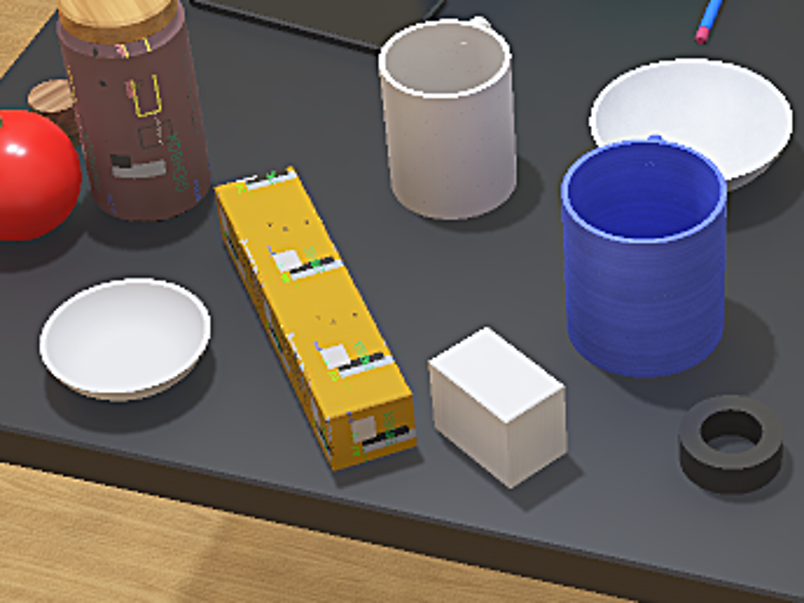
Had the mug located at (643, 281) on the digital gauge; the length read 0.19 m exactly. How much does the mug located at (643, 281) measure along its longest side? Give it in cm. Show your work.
Real size: about 19.0 cm (given)
There's nothing to calculate: the length is 19.0 cm.
